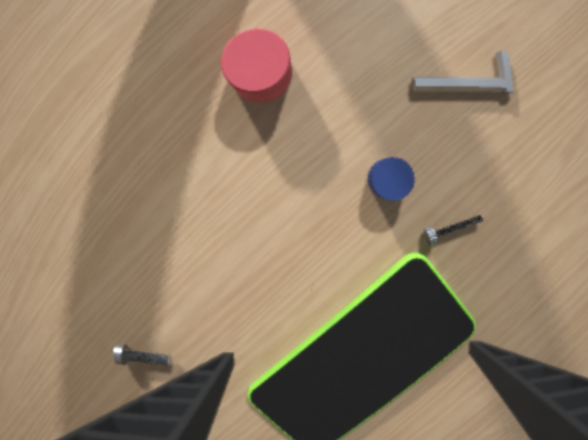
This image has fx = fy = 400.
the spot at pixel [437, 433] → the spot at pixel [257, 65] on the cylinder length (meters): 0.28
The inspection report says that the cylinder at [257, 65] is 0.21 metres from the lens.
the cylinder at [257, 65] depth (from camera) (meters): 0.21
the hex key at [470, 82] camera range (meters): 0.23
